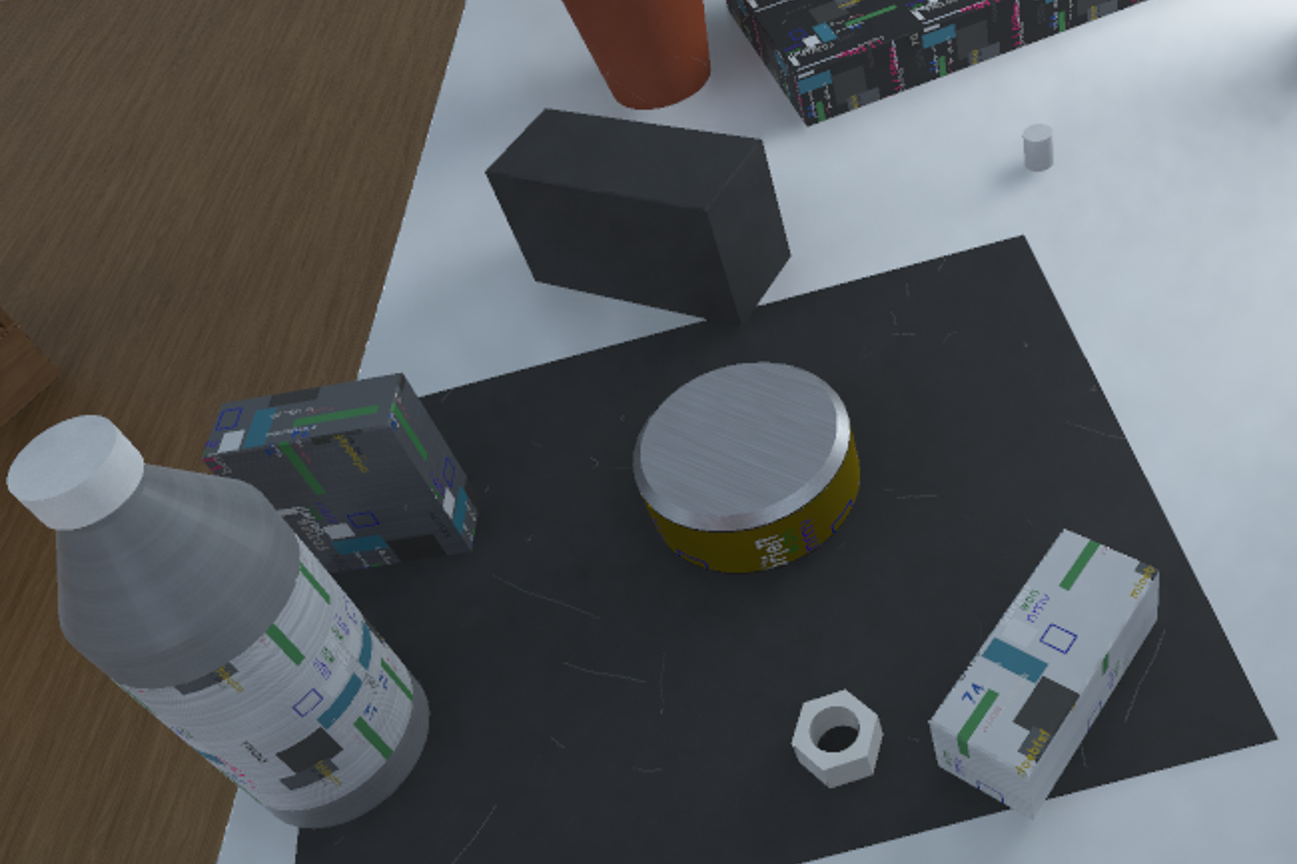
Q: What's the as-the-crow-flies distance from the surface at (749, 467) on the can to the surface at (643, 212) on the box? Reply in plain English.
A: My estimate is 14 centimeters.
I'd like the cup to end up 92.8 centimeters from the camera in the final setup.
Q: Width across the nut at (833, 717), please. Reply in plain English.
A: About 2.8 centimeters.
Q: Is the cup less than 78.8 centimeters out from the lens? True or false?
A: true
